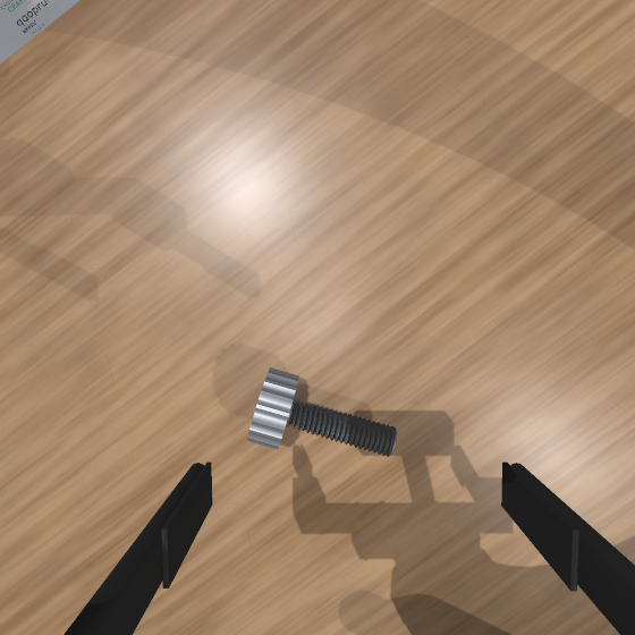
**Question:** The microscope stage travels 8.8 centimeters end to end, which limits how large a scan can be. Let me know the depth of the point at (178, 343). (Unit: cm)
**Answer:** 28.2 centimeters

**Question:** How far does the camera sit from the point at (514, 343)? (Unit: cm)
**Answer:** 28.4 centimeters

